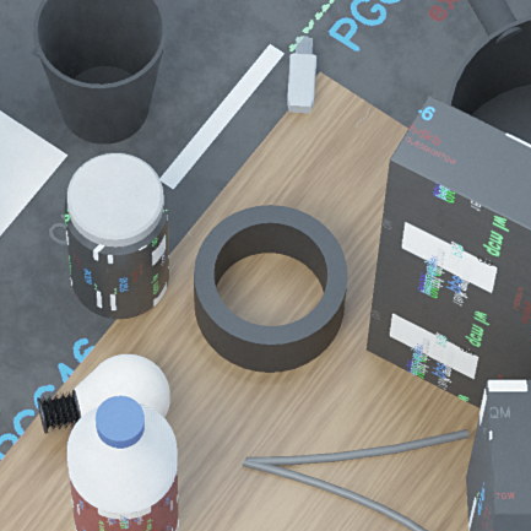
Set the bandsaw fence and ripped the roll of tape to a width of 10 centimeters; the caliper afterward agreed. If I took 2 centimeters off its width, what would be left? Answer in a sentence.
That would be 8 centimeters.
